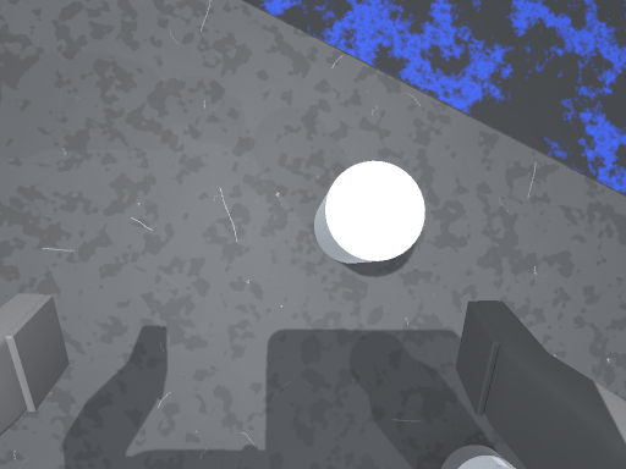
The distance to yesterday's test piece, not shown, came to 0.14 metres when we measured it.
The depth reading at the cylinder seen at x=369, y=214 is 0.195 metres.
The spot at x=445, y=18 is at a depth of 1.124 metres.
